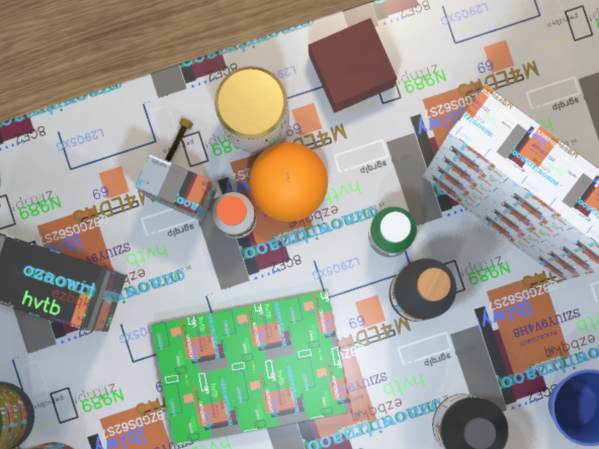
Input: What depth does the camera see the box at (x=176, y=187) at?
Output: 55.4 inches
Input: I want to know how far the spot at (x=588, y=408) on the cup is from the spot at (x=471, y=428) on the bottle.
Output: 8.3 inches
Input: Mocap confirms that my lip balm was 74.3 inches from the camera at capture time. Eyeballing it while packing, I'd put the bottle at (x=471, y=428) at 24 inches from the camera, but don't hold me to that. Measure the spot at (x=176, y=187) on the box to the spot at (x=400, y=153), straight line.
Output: 10.2 inches
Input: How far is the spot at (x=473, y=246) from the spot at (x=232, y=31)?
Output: 31.6 inches
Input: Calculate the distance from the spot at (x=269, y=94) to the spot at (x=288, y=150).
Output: 2.7 inches
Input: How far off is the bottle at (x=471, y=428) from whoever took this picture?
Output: 52.1 inches
